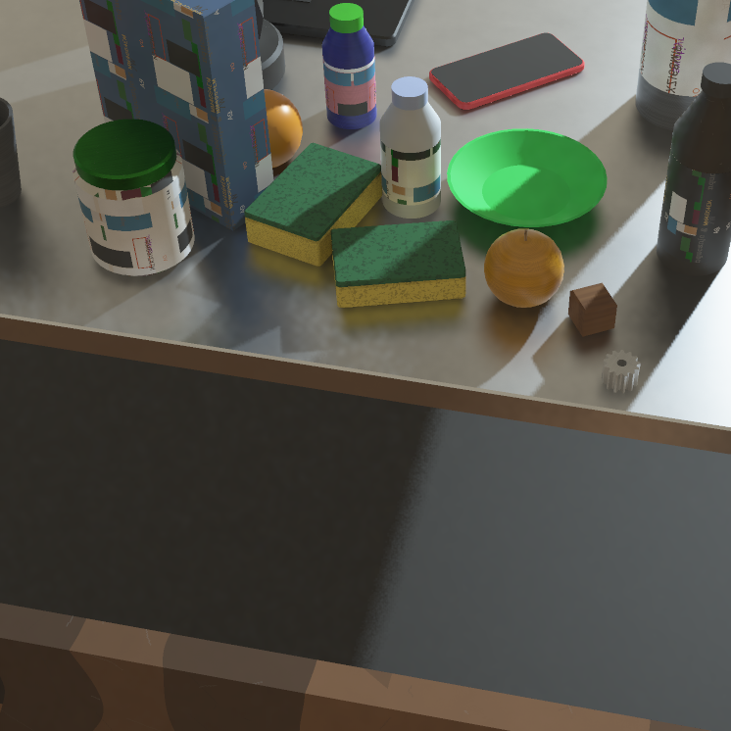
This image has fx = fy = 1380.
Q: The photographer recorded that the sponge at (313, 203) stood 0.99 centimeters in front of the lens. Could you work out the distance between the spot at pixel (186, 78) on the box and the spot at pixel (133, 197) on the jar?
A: My estimate is 10.5 centimeters.
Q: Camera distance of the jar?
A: The camera is 107.7 centimeters from the jar.
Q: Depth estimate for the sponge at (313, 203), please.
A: I think there's been a mix-up: it looks like 116 centimeters, not 0.99 centimeters.
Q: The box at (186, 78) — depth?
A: 109.6 centimeters.
